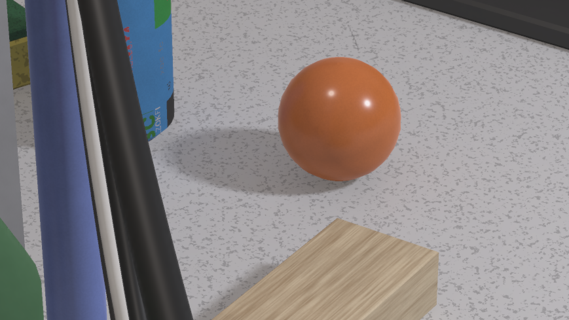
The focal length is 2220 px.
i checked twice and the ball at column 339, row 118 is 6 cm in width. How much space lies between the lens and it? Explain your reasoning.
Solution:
Real size ~ 6.0 cm (given)
Endpoints: (278, 119), (400, 119)
Size in the image = 400 - 278 = 122 px
Distance = focal length * real size / size in the image = 2220 * 6.0 / 122 = 109.2 cm
